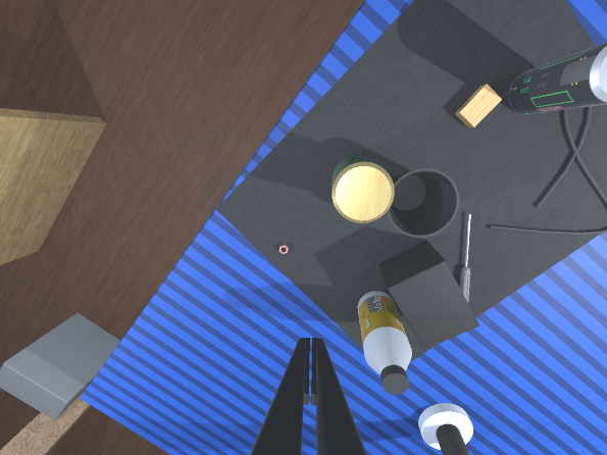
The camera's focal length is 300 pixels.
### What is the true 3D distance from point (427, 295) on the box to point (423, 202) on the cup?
~13 cm.

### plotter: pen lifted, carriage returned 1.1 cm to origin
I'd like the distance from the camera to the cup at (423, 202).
~41.9 cm.

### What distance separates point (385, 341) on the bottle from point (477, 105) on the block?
~31.8 cm.

